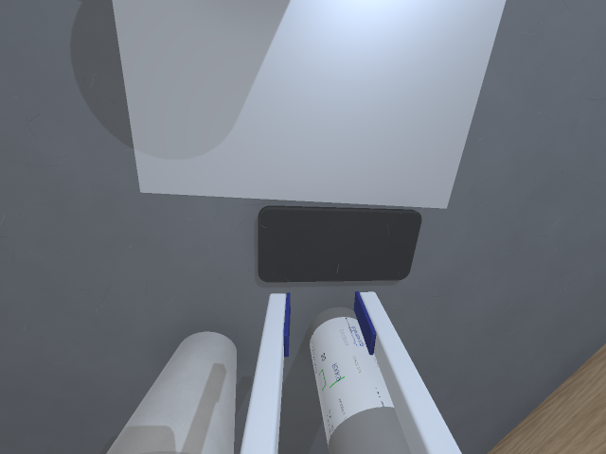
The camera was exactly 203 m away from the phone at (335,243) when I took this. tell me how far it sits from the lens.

I think there's been a mix-up: it looks like 203 mm, not 203 m.

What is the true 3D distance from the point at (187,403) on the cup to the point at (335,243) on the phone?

159 mm

